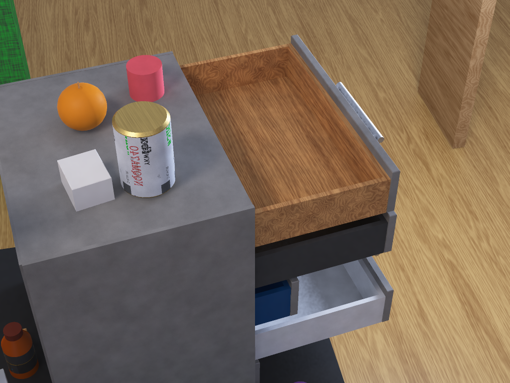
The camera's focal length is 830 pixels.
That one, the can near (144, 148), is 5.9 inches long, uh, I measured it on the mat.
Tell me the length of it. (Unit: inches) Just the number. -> 5.9
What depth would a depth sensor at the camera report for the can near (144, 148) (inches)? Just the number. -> 48.8
